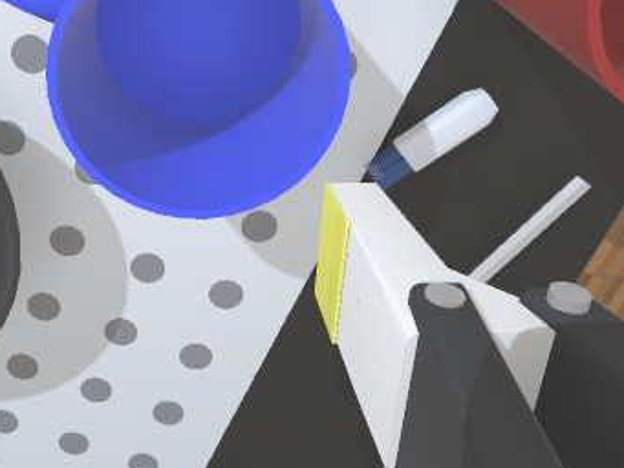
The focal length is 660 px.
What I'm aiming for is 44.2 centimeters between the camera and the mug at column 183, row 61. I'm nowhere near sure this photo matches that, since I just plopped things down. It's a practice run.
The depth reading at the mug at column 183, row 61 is 25.5 centimeters.
